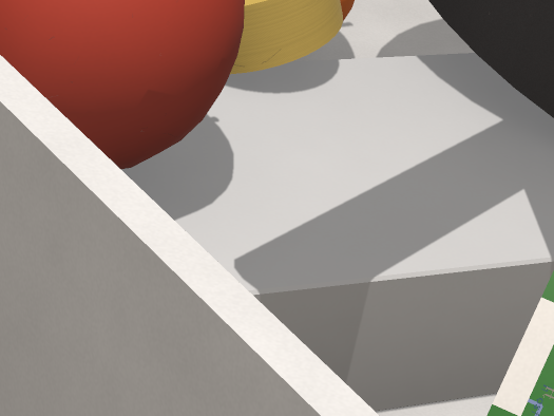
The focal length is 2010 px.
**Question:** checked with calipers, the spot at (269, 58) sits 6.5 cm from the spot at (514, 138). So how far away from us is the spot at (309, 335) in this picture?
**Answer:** The spot at (309, 335) sits 43.1 cm from the camera.

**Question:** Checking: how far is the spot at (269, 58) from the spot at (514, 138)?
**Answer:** Between the spot at (269, 58) and the spot at (514, 138), the distance is 6.5 cm.

